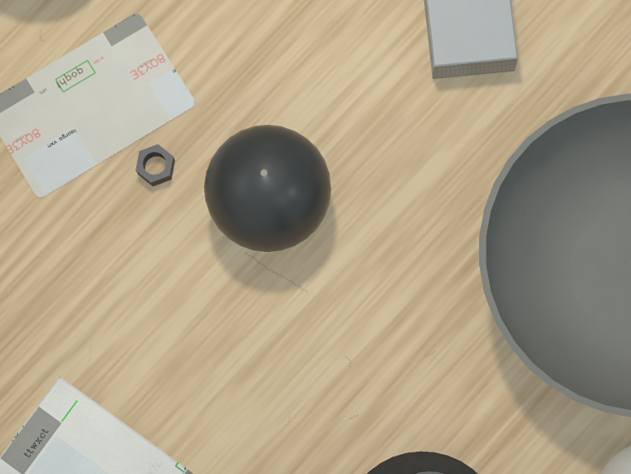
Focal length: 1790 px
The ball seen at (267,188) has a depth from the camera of 77.3 cm.
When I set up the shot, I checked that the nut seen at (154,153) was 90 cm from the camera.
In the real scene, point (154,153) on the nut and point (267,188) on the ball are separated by 8.7 cm, point to point.
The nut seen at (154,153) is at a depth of 90 cm.
